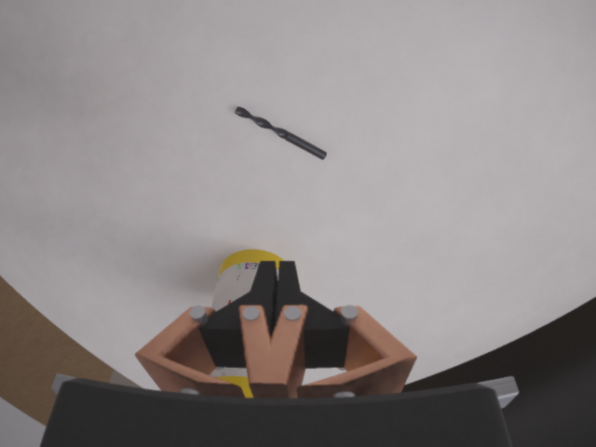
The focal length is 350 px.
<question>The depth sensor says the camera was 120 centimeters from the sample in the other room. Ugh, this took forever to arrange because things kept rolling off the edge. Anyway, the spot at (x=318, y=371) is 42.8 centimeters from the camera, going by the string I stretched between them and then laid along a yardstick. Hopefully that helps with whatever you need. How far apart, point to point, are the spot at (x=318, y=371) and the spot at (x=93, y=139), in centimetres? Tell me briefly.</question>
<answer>Straight-line distance, the spot at (x=318, y=371) to the spot at (x=93, y=139): 37.4 centimeters.</answer>
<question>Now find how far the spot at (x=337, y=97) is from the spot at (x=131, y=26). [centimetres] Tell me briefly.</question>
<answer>Taking depth into account, the spot at (x=131, y=26) and the spot at (x=337, y=97) are 15.2 centimeters apart.</answer>
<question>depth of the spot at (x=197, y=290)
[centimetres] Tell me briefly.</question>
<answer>The spot at (x=197, y=290) sits 33.6 centimeters from the camera.</answer>
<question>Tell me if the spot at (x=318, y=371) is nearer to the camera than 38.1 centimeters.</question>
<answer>No.</answer>
